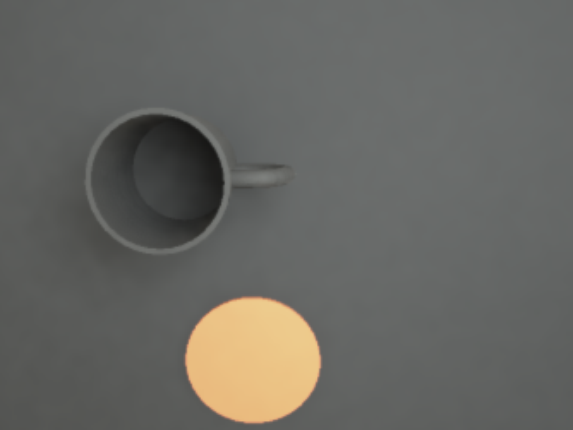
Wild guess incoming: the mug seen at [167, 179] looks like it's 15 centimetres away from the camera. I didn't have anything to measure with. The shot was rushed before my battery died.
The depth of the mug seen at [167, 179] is 37.2 centimetres.
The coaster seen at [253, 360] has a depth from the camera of 39.6 centimetres.
